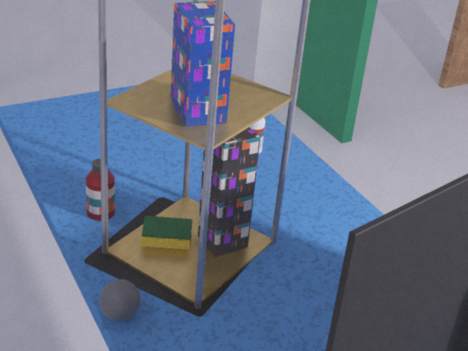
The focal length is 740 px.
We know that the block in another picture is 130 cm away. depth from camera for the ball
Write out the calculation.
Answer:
Real span ≈ 6.4 cm
Opposite edges: (99, 300), (140, 300)
Span in pixels = 140 − 99 = 41 px
Distance = focal length × real span ÷ span in pixels = 740 × 6.4 ÷ 41 = 115.5 cm
